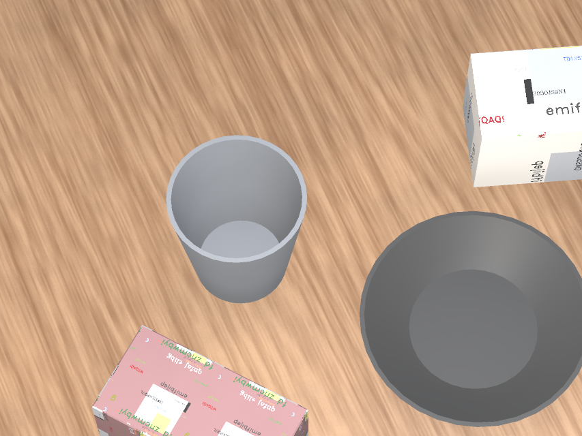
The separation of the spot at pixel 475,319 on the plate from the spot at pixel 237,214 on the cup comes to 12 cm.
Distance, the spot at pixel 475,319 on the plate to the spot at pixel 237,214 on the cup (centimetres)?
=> 12
